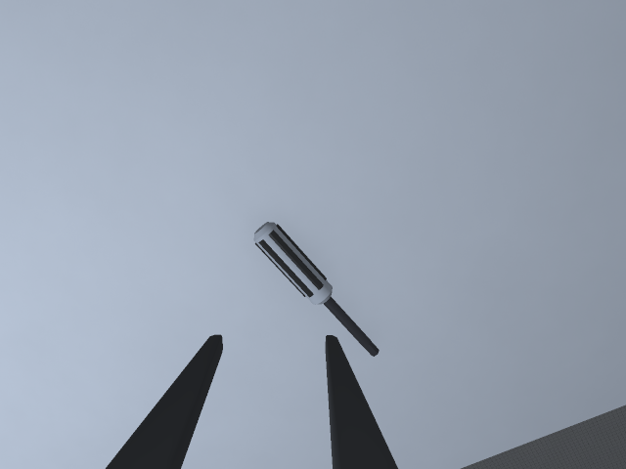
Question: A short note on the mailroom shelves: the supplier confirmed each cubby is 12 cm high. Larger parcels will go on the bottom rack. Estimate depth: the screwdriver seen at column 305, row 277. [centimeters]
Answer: approximately 23 cm

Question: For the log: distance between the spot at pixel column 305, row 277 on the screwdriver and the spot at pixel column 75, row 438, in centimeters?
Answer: approximately 24 cm

